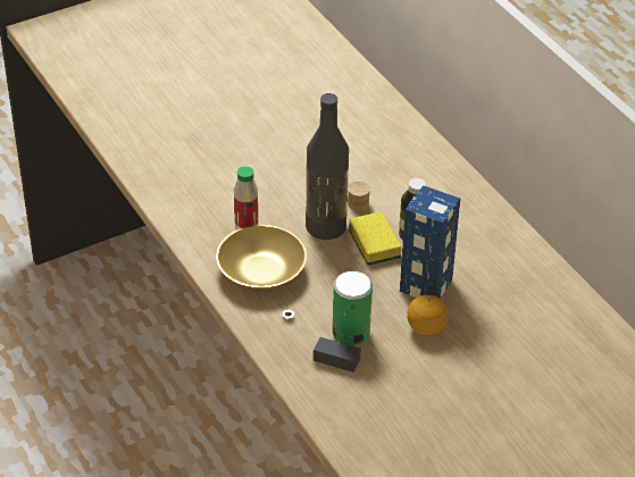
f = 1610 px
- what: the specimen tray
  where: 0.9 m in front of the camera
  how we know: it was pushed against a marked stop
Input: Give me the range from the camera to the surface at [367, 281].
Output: It's roughly 2.73 m from the lens.
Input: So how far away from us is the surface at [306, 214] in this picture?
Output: 2.98 m or so.
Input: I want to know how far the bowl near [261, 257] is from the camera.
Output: 2.94 m.
